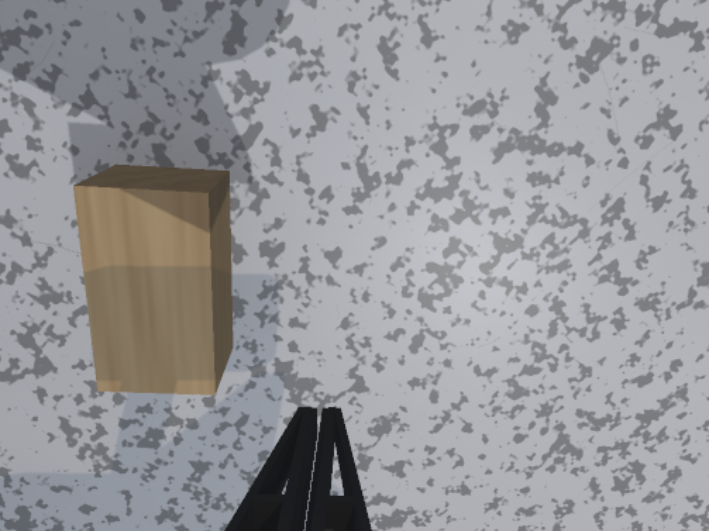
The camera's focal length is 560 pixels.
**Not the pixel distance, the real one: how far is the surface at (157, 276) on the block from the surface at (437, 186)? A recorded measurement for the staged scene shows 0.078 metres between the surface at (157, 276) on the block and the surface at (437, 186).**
0.078 metres

